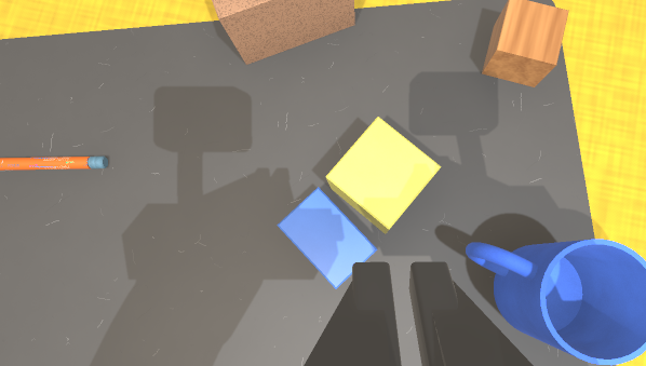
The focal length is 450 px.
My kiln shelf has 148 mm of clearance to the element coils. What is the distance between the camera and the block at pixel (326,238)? It's 327 mm away.
